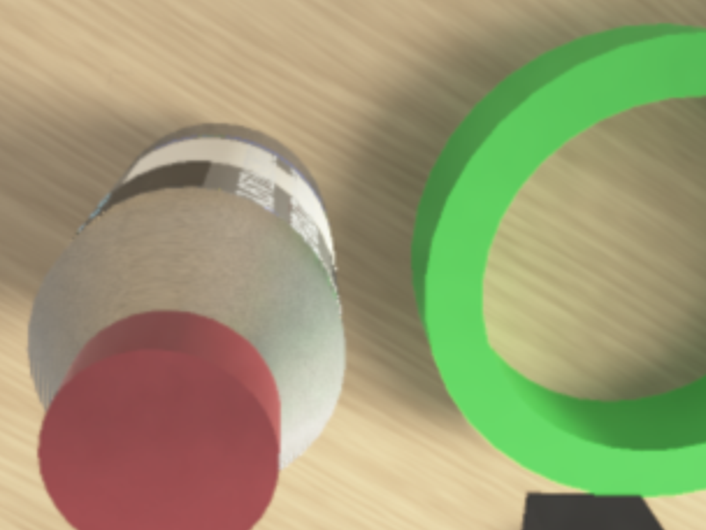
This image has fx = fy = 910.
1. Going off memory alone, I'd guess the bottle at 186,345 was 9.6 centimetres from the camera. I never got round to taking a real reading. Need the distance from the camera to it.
10.8 centimetres
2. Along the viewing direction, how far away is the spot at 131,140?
19.8 centimetres
